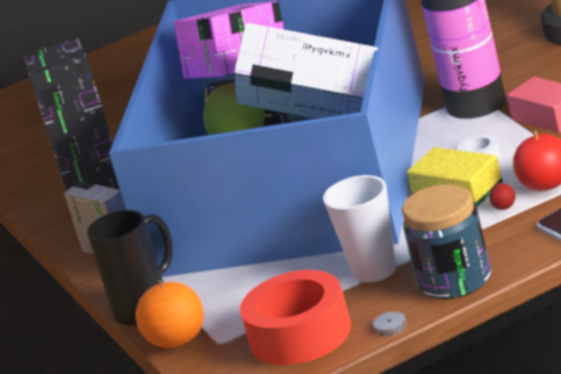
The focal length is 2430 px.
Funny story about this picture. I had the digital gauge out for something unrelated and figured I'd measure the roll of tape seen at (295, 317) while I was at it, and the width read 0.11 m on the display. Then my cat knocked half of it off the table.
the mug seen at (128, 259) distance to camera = 2.72 m
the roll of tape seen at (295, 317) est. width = 0.11 m
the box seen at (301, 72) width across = 0.15 m
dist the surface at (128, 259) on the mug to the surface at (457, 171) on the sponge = 0.4 m
